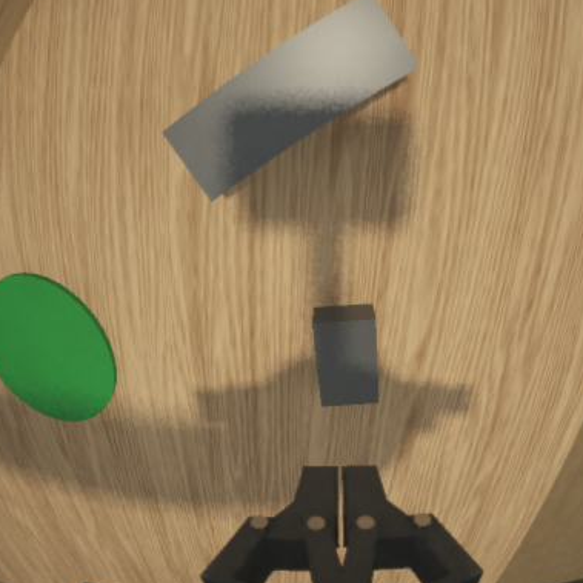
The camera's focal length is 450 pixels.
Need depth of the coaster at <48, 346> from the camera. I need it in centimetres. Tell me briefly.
Close to 22.1 cm.
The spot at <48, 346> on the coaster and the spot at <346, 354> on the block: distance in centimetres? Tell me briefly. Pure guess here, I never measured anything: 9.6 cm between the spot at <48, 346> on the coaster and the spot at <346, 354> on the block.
~16 cm
